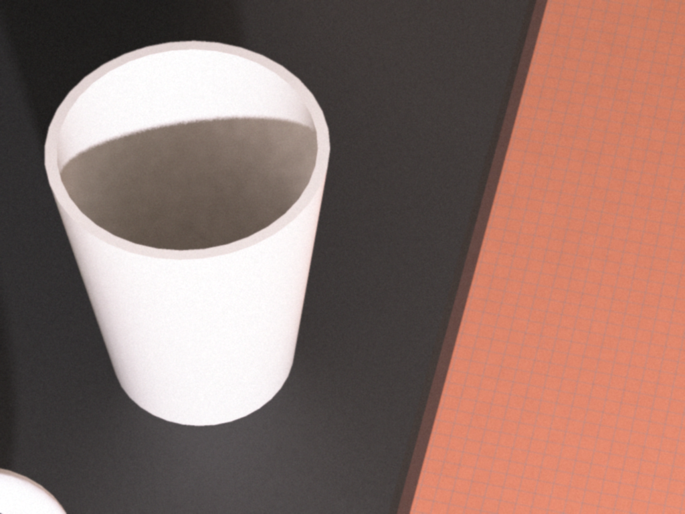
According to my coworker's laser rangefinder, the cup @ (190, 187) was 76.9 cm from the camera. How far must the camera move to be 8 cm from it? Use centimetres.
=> 68.9
